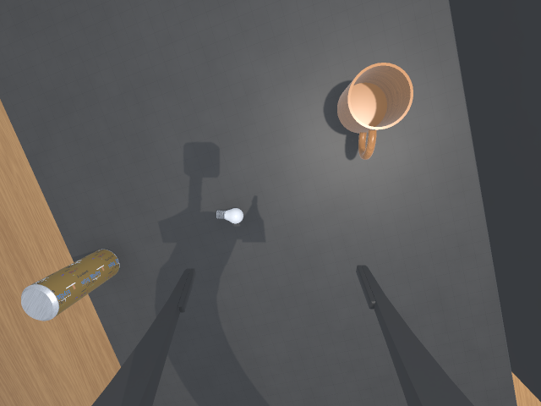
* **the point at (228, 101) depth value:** 41 cm
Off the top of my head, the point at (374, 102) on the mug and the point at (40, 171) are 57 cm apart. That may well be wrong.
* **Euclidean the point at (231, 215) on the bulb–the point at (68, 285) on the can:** 24 cm
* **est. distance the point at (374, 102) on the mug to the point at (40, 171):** 55 cm
